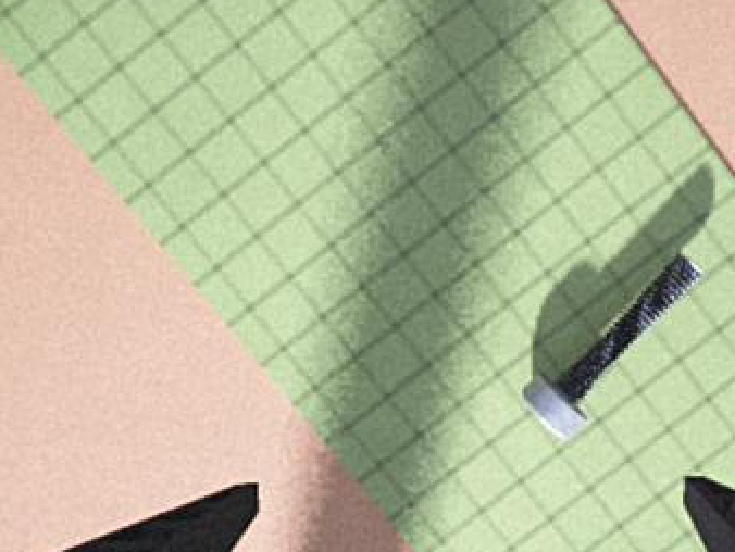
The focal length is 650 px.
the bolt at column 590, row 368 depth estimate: 273 mm.
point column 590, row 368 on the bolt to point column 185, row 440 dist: 194 mm.
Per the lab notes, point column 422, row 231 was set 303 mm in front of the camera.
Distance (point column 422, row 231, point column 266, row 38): 111 mm.
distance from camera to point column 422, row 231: 303 mm.
